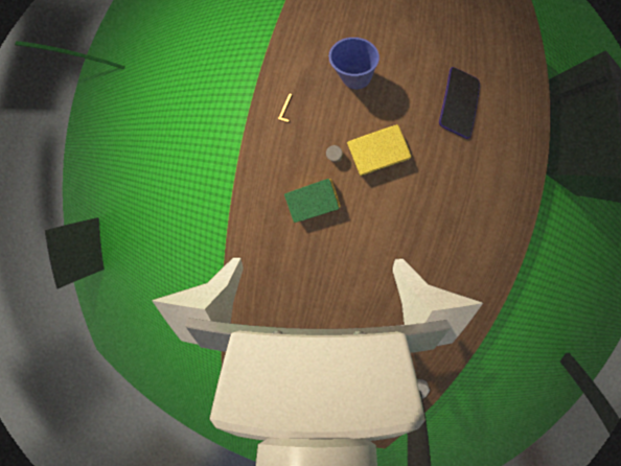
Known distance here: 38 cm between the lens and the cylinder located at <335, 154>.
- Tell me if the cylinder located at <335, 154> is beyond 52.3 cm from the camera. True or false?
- false
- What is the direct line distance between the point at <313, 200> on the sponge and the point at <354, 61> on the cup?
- 28.9 cm
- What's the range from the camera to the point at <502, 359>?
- 111.3 cm
